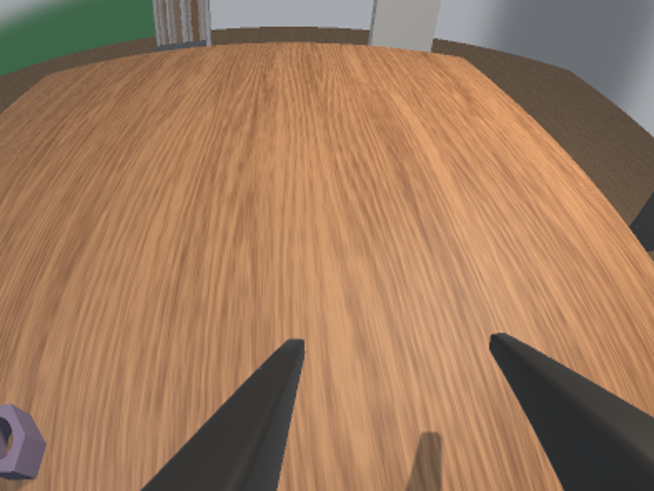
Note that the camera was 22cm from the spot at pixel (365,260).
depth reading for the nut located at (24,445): 10.5cm
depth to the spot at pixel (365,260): 22cm
